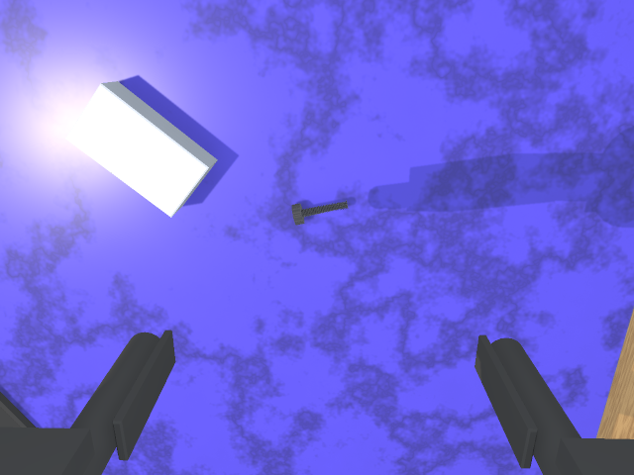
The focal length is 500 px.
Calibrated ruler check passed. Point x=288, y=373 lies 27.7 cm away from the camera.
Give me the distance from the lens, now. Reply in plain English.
Measured from the camera, point x=288, y=373 is 27.7 cm away.
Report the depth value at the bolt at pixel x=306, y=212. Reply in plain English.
The distance between the lens and the bolt at pixel x=306, y=212 is 23.9 cm.
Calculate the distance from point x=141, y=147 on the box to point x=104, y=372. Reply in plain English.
Between point x=141, y=147 on the box and point x=104, y=372, the distance is 13.8 cm.
